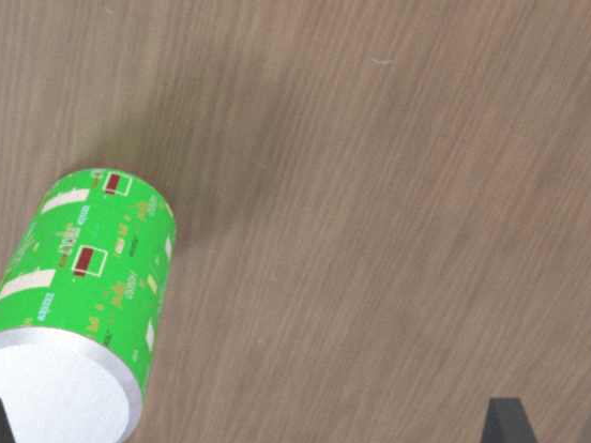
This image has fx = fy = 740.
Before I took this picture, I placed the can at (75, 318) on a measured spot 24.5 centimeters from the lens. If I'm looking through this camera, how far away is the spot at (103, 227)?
29.2 centimeters.
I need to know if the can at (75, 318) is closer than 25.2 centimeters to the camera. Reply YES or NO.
YES.
